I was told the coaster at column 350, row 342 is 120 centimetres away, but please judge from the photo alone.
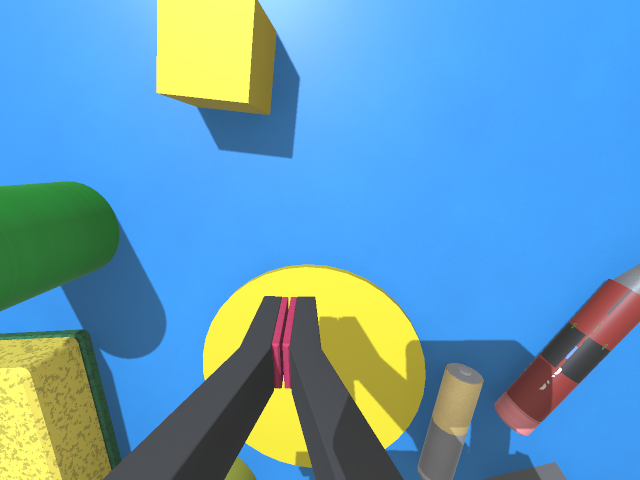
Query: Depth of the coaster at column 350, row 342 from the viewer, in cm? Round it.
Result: 15
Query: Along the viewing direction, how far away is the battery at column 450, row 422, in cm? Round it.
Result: 14
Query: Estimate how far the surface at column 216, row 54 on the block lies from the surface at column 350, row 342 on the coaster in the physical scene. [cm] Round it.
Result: 11
